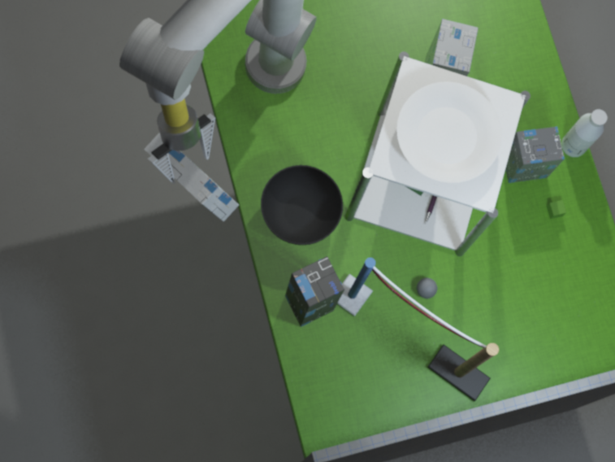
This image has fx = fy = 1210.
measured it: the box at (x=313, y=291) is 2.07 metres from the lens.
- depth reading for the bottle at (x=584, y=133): 2.27 metres
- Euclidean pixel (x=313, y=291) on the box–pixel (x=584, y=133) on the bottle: 0.62 metres
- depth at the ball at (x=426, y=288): 2.25 metres
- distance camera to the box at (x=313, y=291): 2.07 metres
